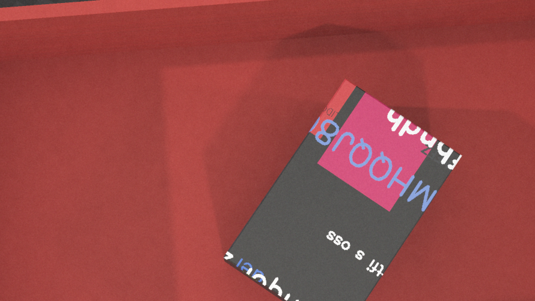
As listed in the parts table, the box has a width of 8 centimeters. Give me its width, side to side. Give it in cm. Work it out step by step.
Real size = 8.0 cm (given)
So the width is 8.0 cm.
